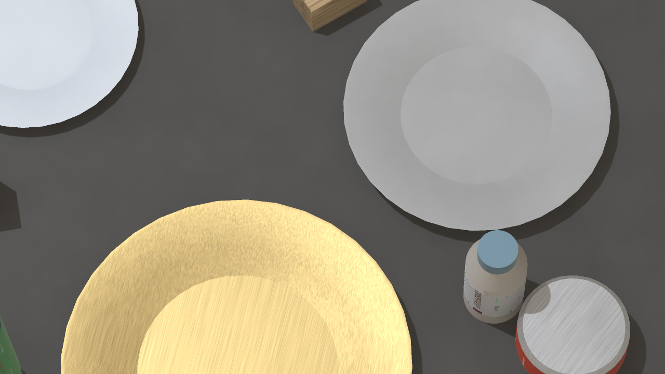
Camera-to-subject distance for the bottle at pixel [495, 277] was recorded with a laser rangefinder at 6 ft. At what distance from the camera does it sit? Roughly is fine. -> 6 ft
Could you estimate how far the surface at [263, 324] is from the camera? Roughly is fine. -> 6 ft
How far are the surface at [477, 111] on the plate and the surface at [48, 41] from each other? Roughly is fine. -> 1 ft
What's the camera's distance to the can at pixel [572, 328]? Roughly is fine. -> 6 ft
